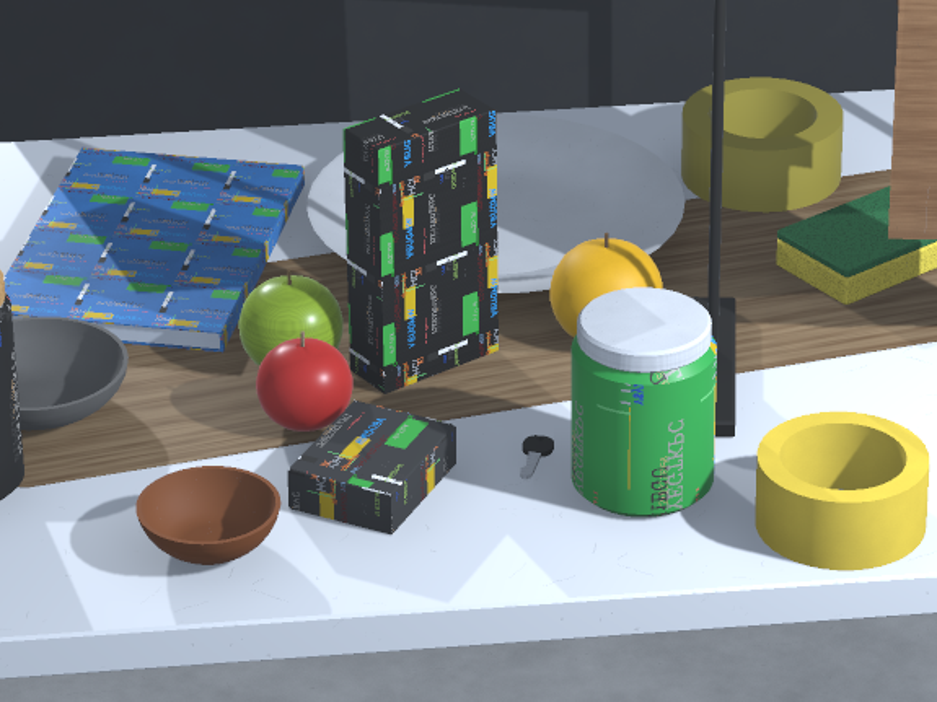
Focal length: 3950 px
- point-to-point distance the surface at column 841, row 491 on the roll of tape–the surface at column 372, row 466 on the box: 0.9 ft
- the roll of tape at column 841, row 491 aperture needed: 0.3 ft
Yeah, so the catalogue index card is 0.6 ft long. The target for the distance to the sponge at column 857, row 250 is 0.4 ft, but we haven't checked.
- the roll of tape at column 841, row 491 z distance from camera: 7.7 ft
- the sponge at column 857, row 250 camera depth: 8.6 ft
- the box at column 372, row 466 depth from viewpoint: 7.9 ft
